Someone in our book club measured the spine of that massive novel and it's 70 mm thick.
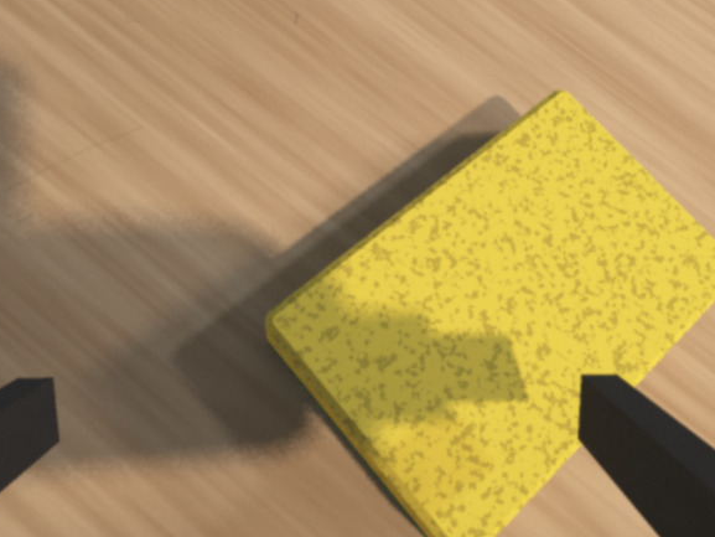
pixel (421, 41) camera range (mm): 195
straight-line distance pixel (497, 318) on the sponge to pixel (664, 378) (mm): 67
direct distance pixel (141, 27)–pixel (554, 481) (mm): 188
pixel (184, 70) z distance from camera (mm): 179
